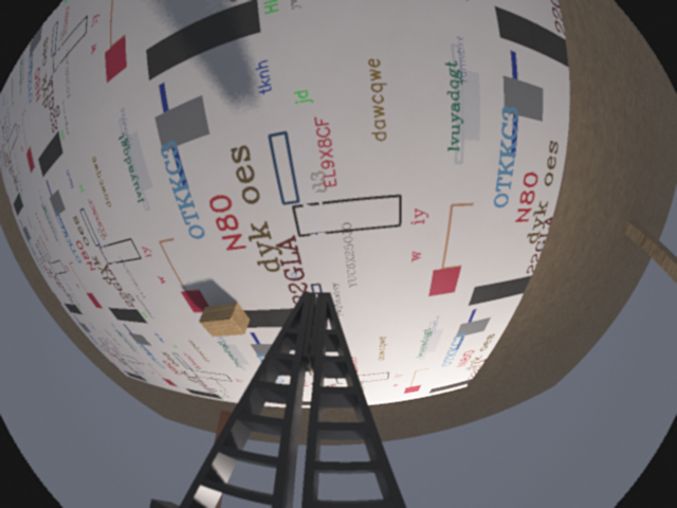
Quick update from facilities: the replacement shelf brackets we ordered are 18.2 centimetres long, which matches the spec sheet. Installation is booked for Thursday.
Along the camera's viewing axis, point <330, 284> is 18.6 centimetres out.
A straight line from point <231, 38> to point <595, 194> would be 165.2 centimetres long.
